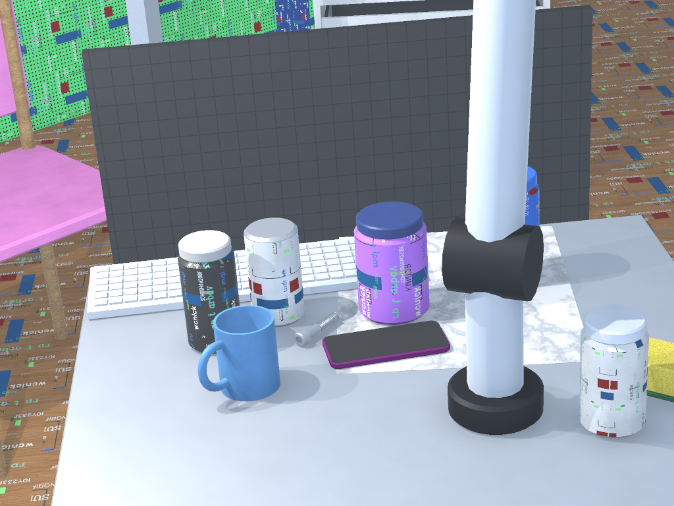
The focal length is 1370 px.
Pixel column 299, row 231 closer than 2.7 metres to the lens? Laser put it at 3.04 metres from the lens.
no
